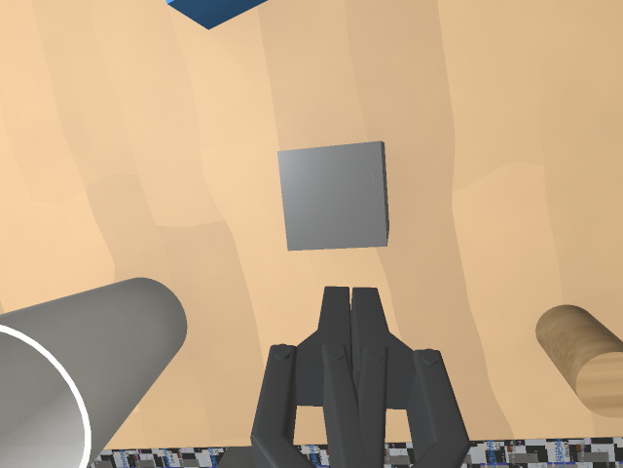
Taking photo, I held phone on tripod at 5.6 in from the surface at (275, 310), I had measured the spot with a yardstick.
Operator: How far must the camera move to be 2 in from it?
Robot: Going by the figure you gave, it's 3.6 in.
